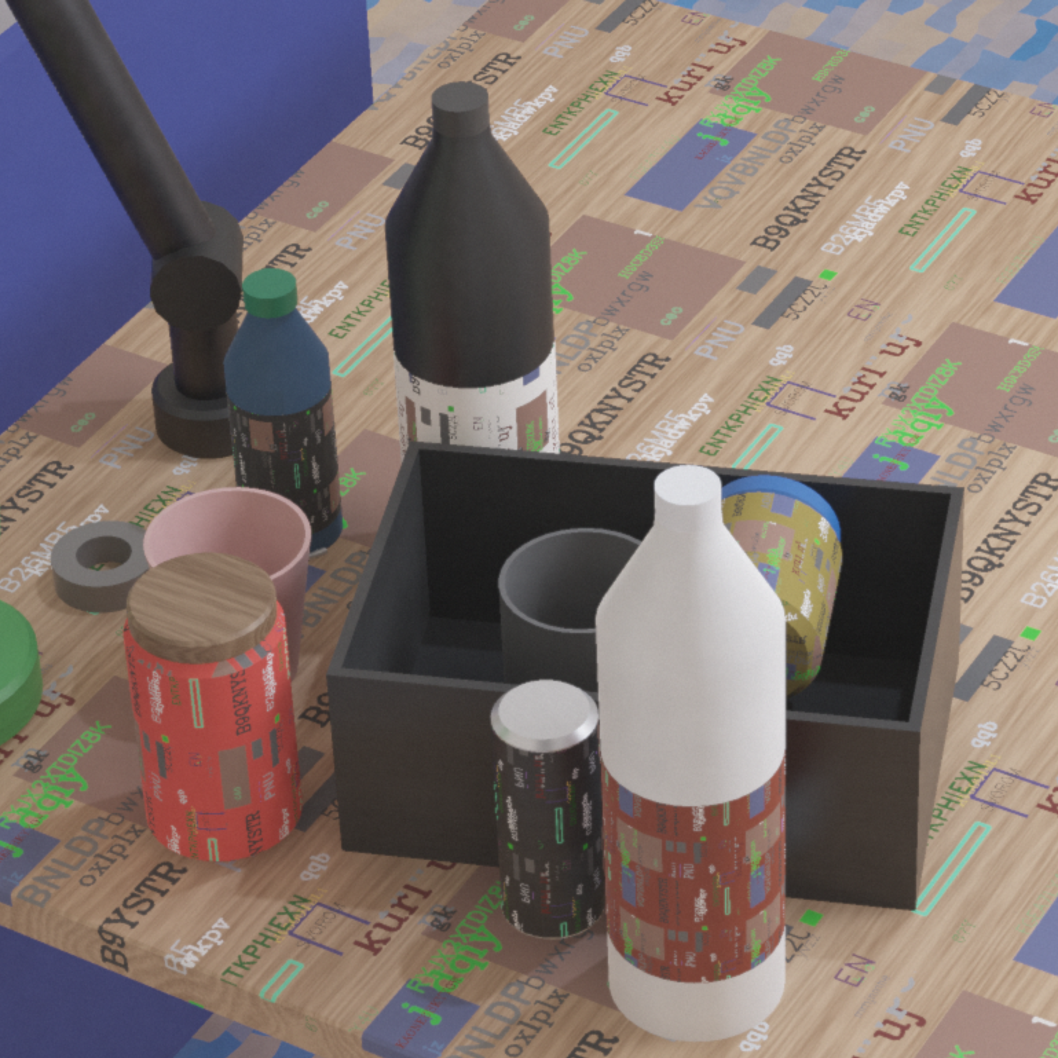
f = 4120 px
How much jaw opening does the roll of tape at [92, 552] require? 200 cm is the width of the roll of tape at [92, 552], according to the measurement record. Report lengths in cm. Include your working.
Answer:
200 cm can't be right, so I'll go by the picture.
Distance from the camera ~ 232.6 cm
Edges: (53, 572), (146, 562)
Span in the image = sqrt((146 - 53)**2 + (572 - 562)**2) = 94 px
True span = distance from the camera * span in the image / focal length = 232.6 * 94 / 4120 = 5.3 cm
